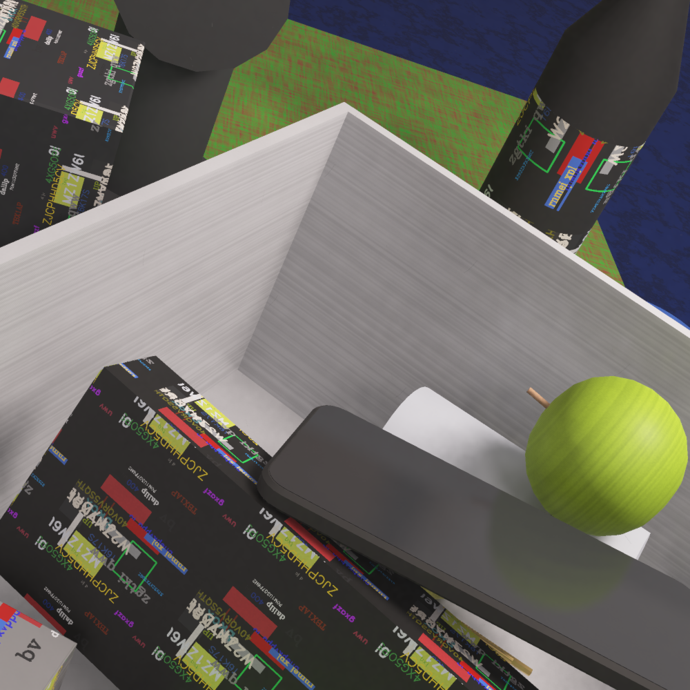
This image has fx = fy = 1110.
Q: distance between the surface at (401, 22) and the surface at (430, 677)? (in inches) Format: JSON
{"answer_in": 126.4}
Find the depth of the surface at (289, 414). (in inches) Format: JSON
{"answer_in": 23.7}
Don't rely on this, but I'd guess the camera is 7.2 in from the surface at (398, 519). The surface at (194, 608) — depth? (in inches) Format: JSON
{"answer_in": 14.5}
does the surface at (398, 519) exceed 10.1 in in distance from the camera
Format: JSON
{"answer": true}
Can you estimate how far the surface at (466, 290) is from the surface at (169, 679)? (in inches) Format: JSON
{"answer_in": 9.1}
